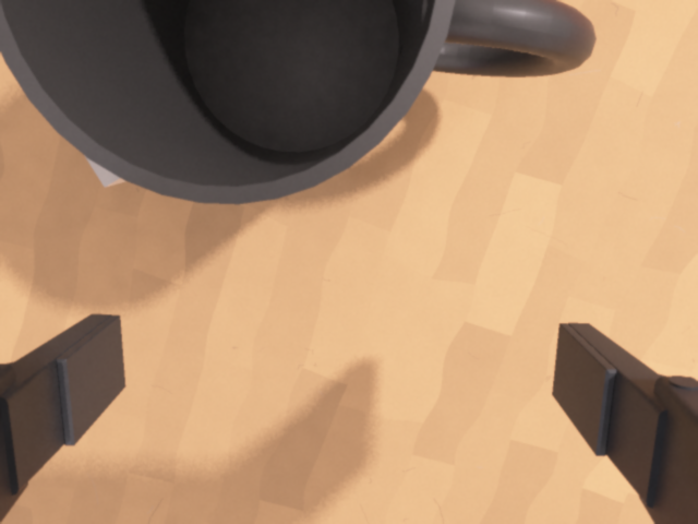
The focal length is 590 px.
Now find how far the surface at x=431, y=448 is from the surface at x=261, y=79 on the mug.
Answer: 14.8 centimeters
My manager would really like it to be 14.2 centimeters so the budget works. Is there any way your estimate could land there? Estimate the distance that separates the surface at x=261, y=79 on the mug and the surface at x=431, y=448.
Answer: 14.8 centimeters
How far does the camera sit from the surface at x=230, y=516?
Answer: 23.7 centimeters
